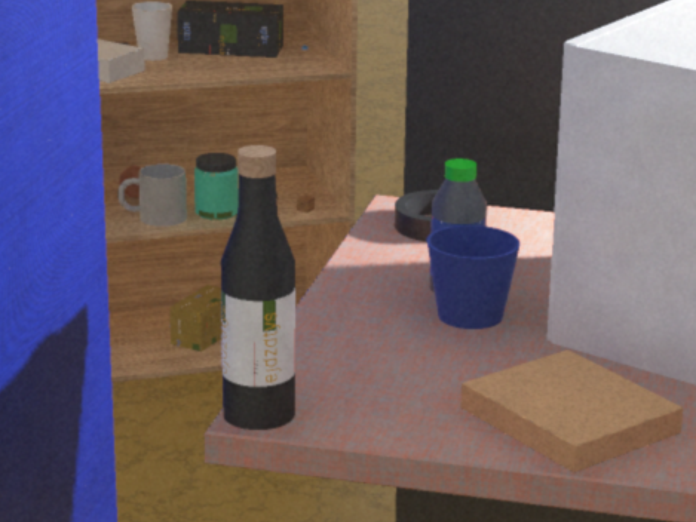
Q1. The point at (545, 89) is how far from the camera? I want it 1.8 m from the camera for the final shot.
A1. around 2.2 m

